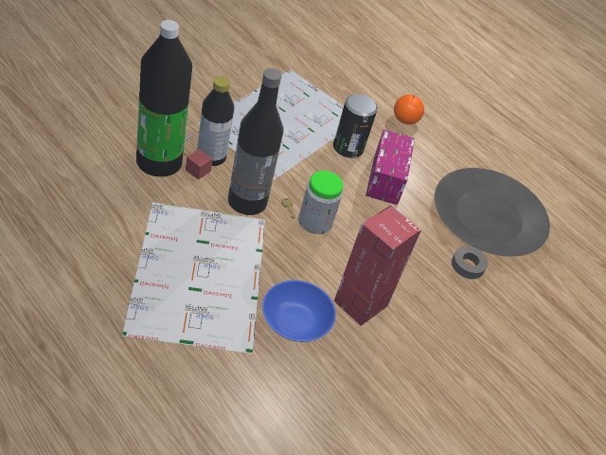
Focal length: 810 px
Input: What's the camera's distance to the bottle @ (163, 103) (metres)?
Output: ~1.4m.
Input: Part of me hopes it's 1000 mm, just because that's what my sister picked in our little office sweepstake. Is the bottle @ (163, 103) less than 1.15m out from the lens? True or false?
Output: False.
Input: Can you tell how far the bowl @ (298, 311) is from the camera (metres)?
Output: ~1.38m.
